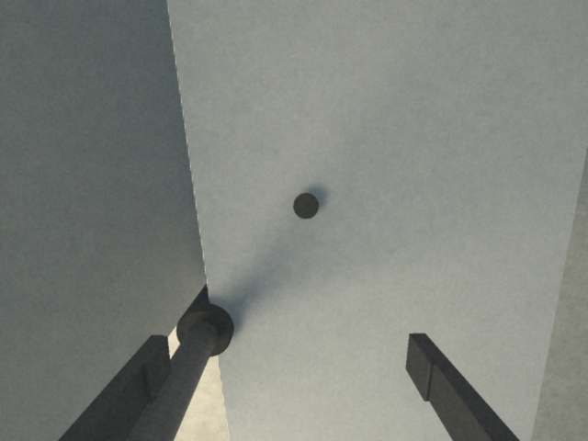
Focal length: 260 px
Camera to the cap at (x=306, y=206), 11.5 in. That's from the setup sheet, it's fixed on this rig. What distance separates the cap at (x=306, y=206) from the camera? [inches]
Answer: 11.5
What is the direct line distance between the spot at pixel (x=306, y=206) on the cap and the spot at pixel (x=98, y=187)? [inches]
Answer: 17.8
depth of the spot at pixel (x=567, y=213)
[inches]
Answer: 11.8
